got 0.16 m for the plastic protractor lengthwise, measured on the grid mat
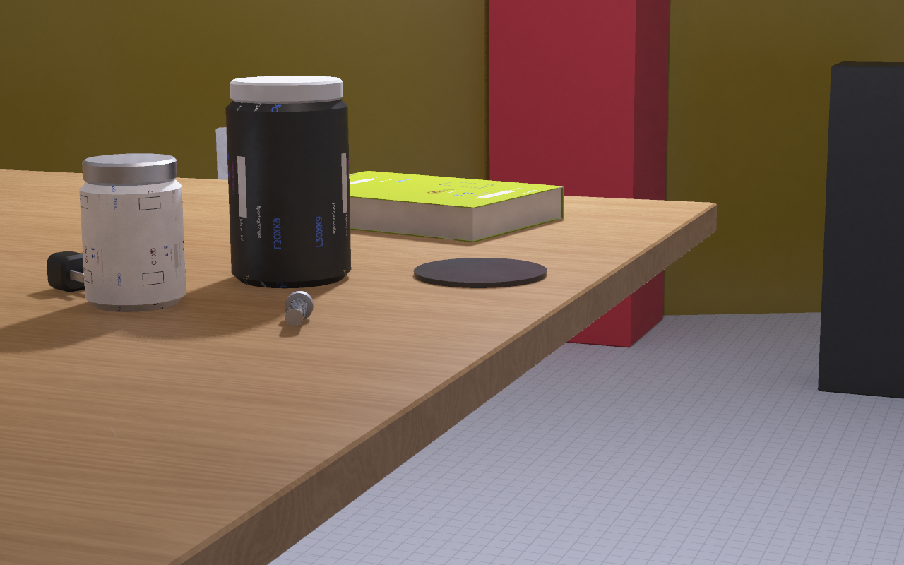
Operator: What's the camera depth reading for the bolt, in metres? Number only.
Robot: 0.989
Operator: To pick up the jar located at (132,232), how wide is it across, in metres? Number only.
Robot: 0.068
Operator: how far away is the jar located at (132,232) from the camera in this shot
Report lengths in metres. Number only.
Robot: 1.033
